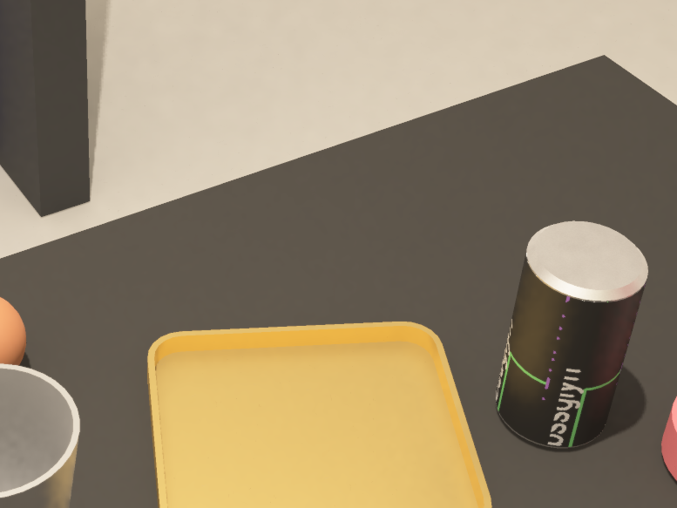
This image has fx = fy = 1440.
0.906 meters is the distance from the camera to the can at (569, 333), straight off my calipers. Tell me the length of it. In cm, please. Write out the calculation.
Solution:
Depth ≈ 90.6 cm (given)
Edge pixels: (537, 444), (597, 224)
Apparent size = √((597 - 537)² + (444 - 224)²) = 228 px
Actual size = depth · apparent size / focal length = 90.6 · 228 / 1440 = 14.3 cm
